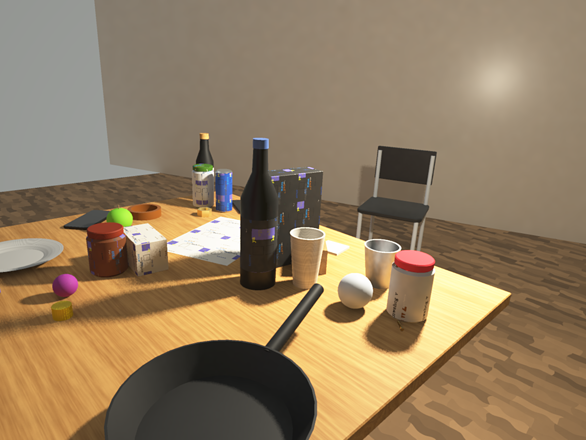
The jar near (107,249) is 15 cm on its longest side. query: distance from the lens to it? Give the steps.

Actual size = 15.0 cm, as given
Endpoints: (104, 222), (110, 277)
Apparent size = sqrt((110 - 104)^2 + (277 - 222)^2) = 55 px
Focal length ≈ 410 px
Distance from the camera = focal length * actual size / apparent size = 410 * 15.0 / 55 = 111.8 cm
